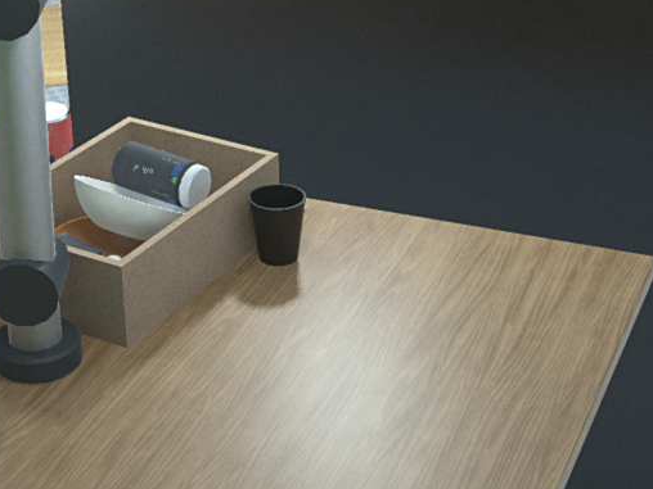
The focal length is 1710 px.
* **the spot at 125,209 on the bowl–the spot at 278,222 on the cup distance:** 0.7 ft
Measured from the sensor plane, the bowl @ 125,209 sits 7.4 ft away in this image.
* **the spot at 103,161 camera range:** 8.2 ft
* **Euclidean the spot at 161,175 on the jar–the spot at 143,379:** 1.1 ft
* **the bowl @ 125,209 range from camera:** 7.4 ft
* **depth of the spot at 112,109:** 9.9 ft
